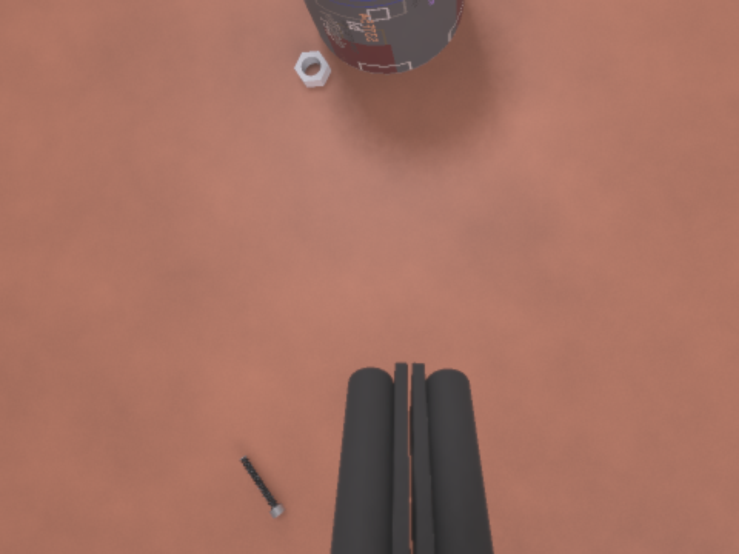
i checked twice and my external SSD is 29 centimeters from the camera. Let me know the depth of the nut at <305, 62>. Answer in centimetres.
Approximately 27.6 centimeters

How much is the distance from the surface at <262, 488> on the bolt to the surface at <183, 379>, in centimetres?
Approximately 5.7 centimeters

